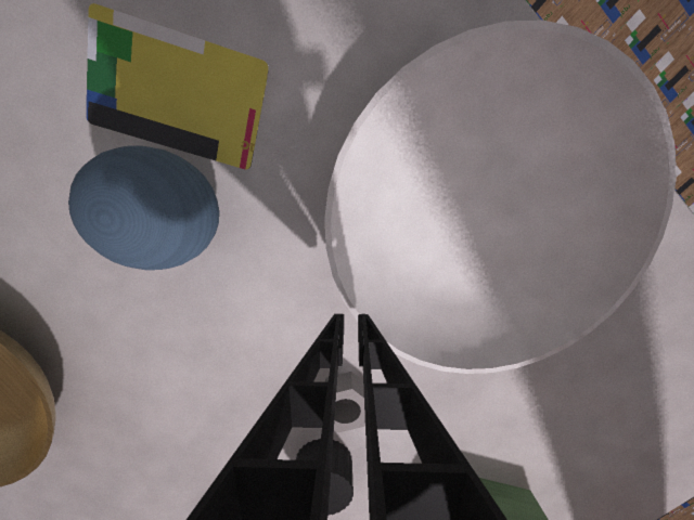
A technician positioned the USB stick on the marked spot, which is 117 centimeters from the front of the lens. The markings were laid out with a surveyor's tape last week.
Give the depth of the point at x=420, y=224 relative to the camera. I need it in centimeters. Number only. 16
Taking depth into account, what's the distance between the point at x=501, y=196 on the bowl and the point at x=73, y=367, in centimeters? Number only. 29.6
